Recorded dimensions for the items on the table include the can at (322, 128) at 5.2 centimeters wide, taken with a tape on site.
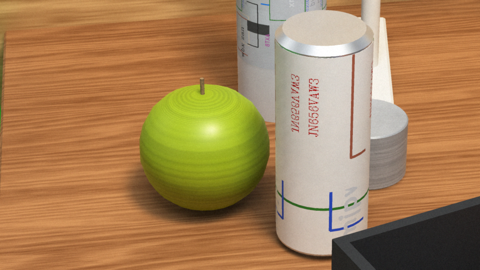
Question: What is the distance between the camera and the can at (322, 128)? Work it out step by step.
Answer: Physical size = 5.2 cm (given)
Opposite edges: (275, 133), (370, 133)
Size in pixels = 370 - 275 = 95 px
Focal length ~ 1320 px
Depth = focal length * physical size / size in pixels = 1320 * 5.2 / 95 = 72.3 cm
